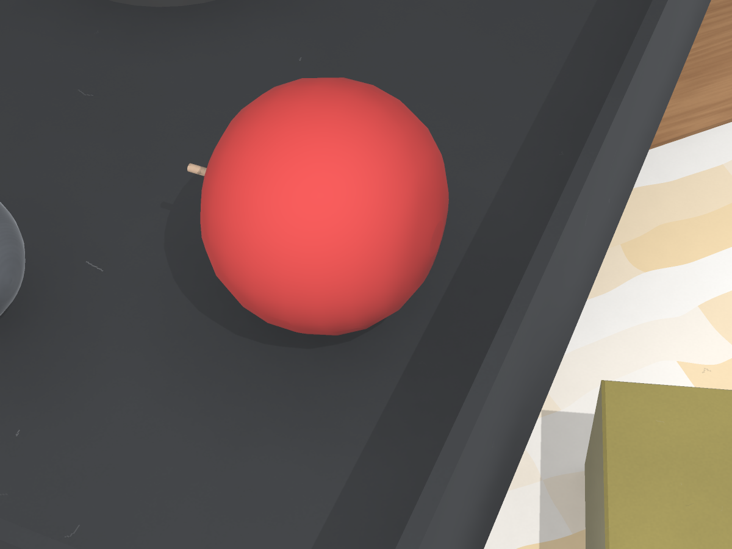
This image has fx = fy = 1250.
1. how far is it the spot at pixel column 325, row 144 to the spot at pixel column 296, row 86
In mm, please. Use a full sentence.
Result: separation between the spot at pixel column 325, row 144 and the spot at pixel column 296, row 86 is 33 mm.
As the crow flies, the spot at pixel column 325, row 144 to the spot at pixel column 296, row 86 is 33 mm.
